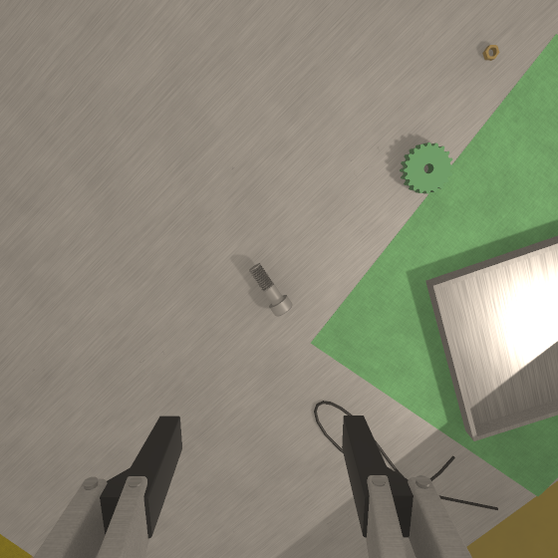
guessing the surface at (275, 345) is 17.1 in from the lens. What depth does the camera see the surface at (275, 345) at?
Approximately 19.6 in

